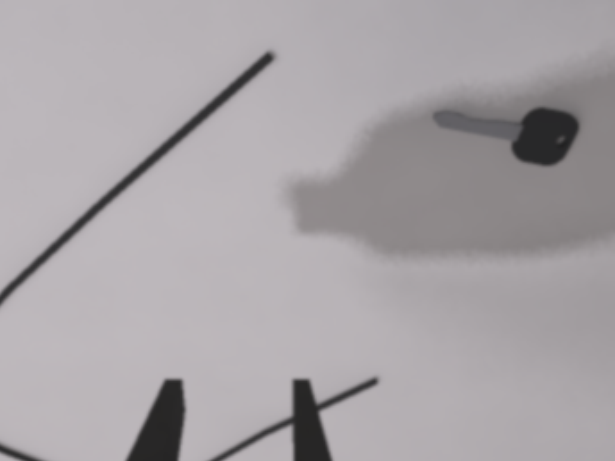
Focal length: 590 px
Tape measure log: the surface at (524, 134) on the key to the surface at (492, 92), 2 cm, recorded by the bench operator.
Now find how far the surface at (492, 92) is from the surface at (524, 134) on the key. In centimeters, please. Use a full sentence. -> In the real scene, the surface at (524, 134) on the key and the surface at (492, 92) are separated by 2 cm, point to point.
